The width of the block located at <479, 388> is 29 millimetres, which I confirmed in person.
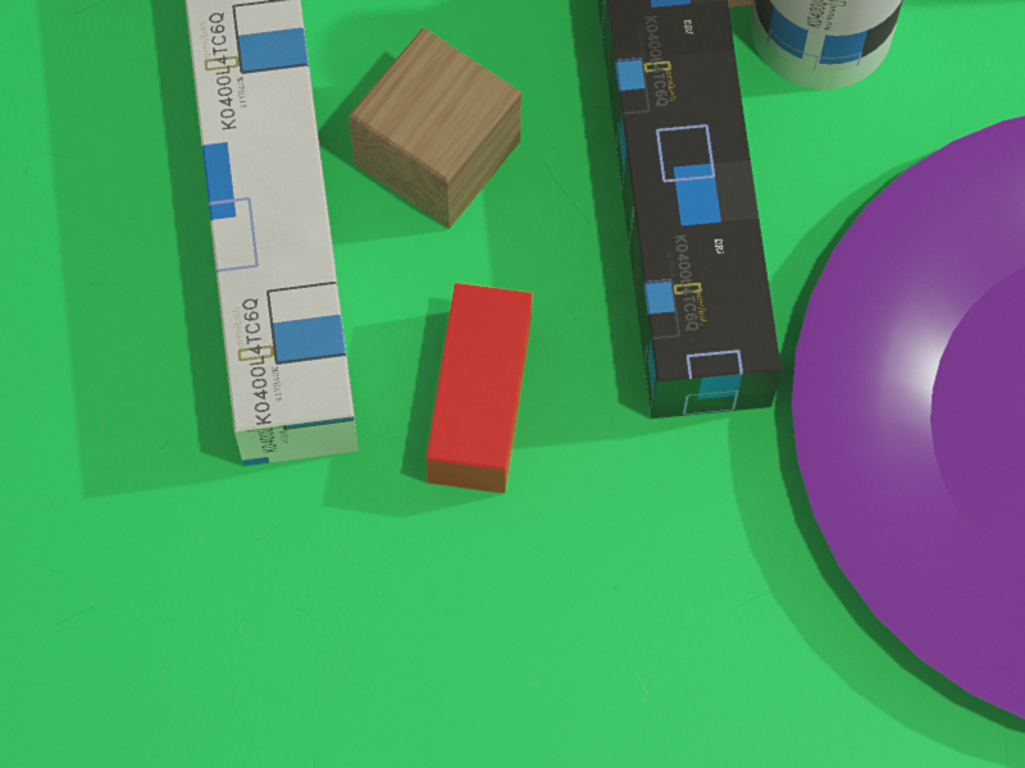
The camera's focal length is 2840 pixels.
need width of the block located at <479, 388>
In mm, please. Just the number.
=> 29
